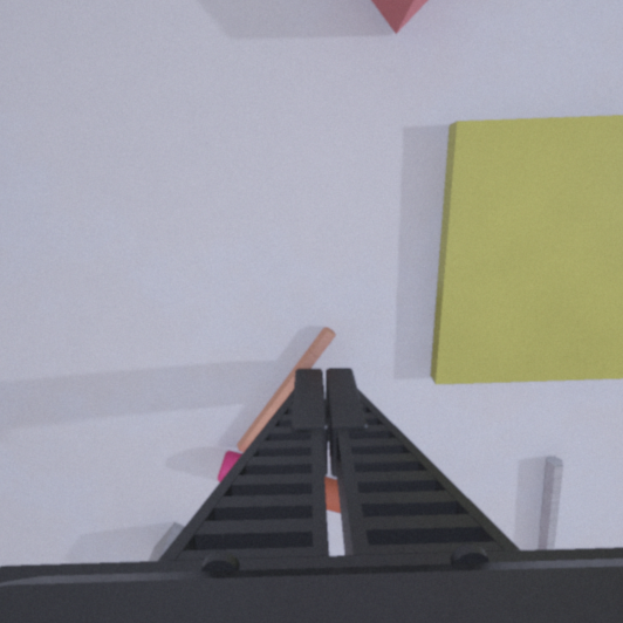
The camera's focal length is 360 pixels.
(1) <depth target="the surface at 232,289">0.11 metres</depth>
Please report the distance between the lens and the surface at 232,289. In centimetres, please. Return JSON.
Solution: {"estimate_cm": 11}
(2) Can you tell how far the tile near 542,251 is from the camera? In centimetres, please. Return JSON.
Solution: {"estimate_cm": 9.9}
